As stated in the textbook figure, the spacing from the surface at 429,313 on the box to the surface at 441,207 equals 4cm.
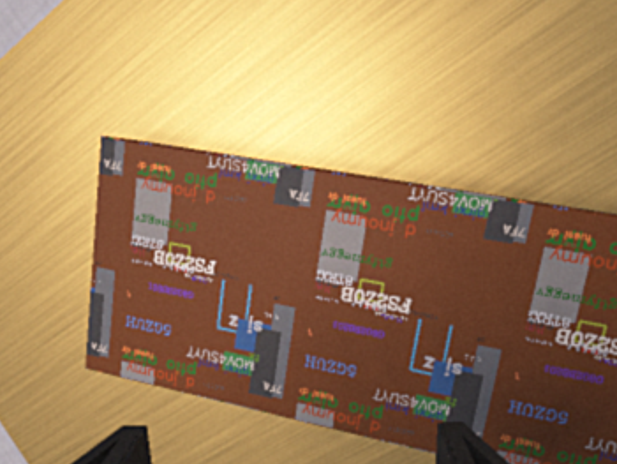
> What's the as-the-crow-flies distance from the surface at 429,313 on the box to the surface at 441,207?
4cm
